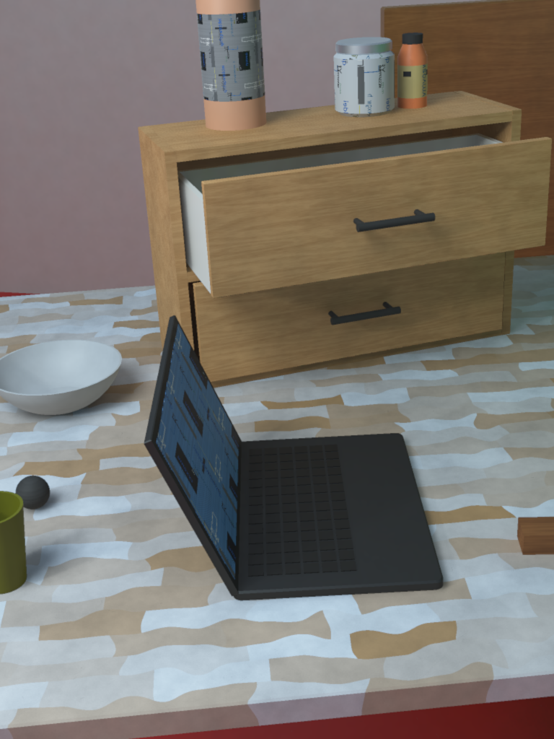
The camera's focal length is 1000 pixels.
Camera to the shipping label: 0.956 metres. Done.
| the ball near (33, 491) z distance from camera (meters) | 1.157 |
